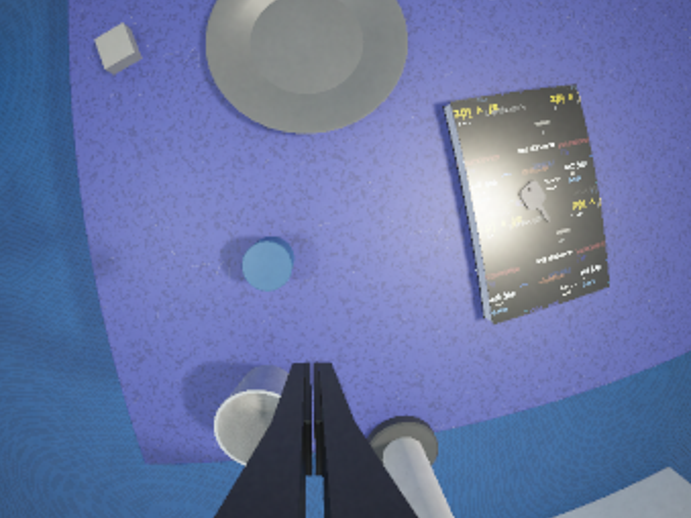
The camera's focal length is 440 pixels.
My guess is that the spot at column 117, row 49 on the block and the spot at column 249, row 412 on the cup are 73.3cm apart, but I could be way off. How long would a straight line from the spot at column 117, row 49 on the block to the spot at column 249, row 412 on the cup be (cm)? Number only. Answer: 43.7
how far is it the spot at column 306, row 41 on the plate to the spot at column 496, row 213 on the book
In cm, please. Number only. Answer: 27.7
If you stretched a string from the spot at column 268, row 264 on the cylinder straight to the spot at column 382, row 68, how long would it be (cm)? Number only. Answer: 23.9
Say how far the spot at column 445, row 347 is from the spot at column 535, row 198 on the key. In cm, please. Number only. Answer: 19.8
